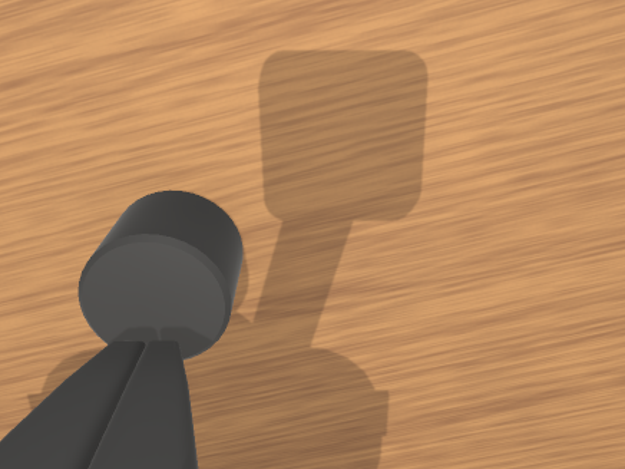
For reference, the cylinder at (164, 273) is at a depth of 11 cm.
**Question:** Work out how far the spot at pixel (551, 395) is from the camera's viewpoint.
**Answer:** 15.7 cm

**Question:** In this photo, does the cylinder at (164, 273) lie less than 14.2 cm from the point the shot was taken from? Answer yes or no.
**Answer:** Yes

